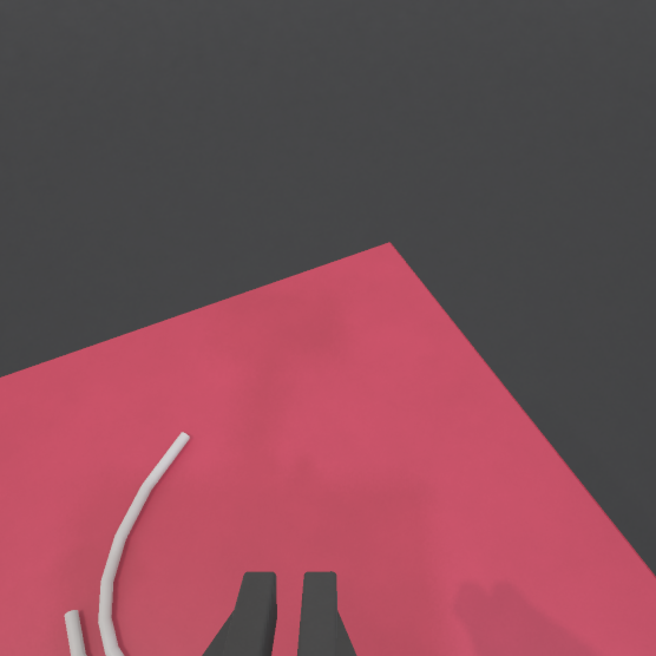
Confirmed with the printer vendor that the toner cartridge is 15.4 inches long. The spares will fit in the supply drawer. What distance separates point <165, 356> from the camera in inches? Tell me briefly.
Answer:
Somewhere near 14.2 inches.
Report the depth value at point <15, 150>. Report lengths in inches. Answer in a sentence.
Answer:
I'd estimate 87.4 inches.
